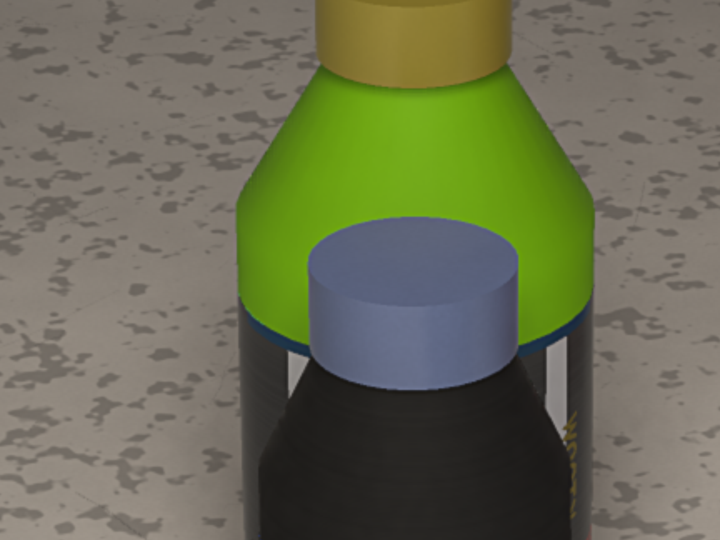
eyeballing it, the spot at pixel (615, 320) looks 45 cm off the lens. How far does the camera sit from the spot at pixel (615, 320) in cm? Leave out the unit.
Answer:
87.3
